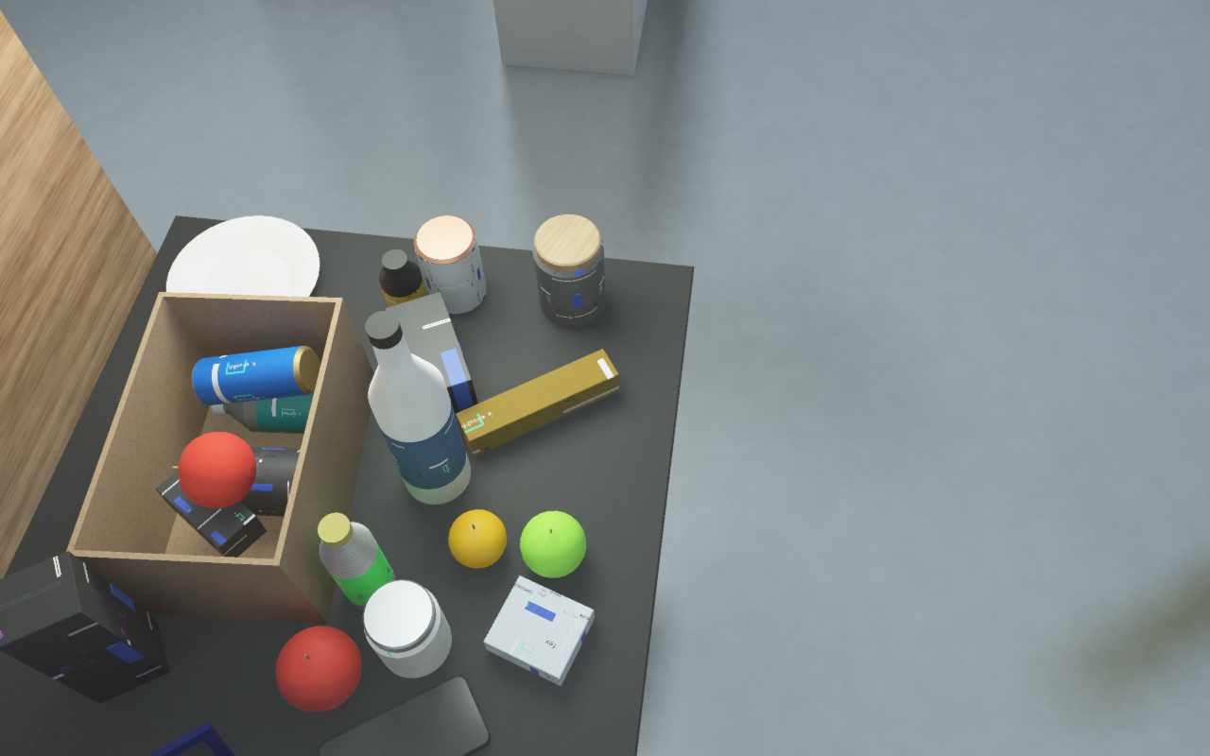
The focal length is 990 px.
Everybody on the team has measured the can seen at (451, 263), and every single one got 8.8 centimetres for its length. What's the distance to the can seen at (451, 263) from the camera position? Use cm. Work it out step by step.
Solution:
True size = 8.8 cm (your figure)
Edges: (439, 216), (463, 312)
Size in the image = √((463 − 439)² + (312 − 216)²) = 99 px
Distance = focal length × true size / size in the image = 990 × 8.8 / 99 = 88.0 cm
